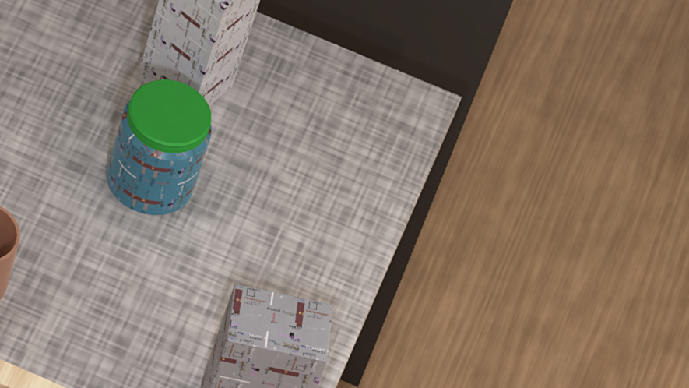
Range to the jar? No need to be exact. 359 centimetres.
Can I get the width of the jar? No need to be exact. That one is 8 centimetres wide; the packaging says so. 8 centimetres.
